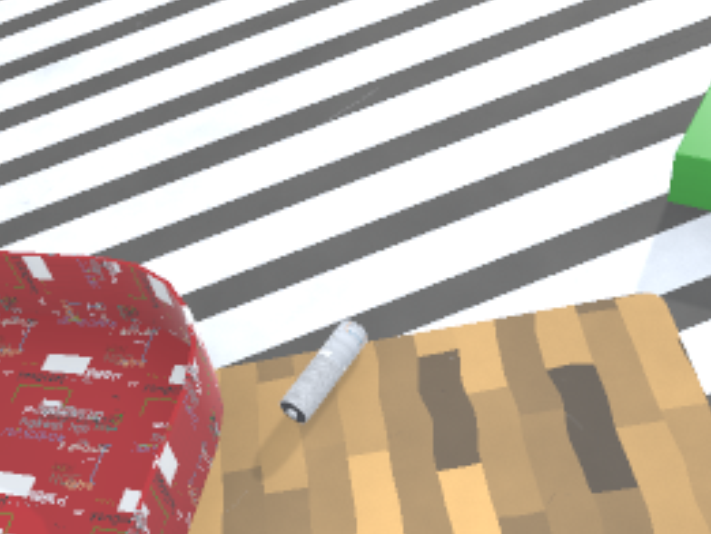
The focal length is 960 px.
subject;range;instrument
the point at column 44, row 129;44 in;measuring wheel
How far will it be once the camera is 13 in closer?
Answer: Going by the figure you gave, it's 31 in.
